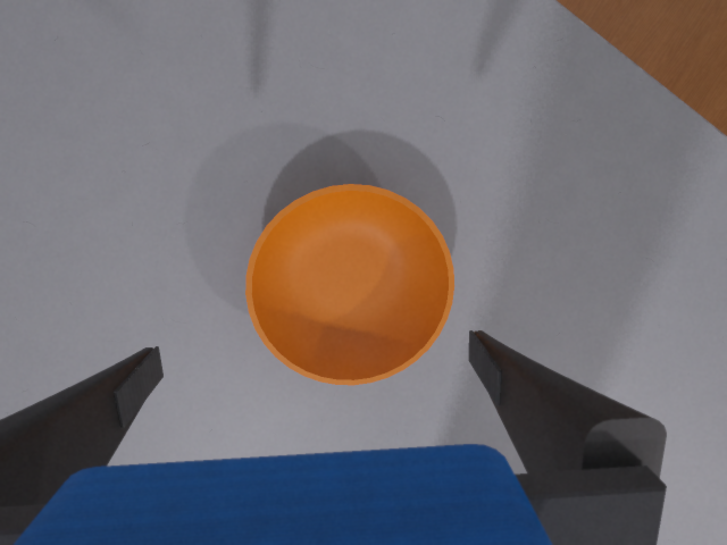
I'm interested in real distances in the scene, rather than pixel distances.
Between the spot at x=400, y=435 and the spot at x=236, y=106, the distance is 8.3 inches.
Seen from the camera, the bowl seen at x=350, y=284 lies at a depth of 9.8 inches.
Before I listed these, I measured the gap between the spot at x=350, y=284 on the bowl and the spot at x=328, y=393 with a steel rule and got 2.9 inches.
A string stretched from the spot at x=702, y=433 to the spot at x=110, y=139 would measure 16.8 inches.
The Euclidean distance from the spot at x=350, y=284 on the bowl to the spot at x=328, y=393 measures 2.9 inches.
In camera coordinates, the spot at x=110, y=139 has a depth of 9.3 inches.
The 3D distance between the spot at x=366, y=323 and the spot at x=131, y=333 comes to 5.4 inches.
